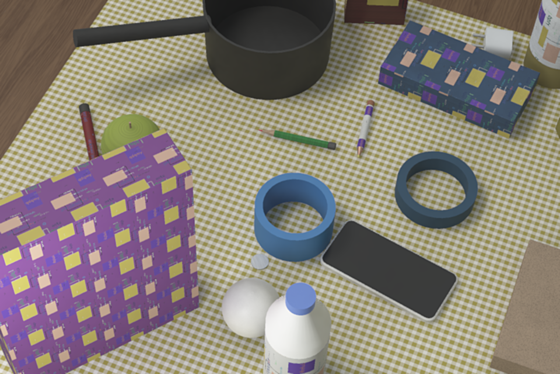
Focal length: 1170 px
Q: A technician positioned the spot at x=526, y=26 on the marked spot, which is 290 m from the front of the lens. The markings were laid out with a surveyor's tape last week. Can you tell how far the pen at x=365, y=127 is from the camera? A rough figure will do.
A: Looks like 149 centimeters.
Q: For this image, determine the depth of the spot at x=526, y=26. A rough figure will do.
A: 290 m can't be right. It looks like about 288 centimeters.
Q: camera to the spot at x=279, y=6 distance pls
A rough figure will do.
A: Depth: 160 centimeters.
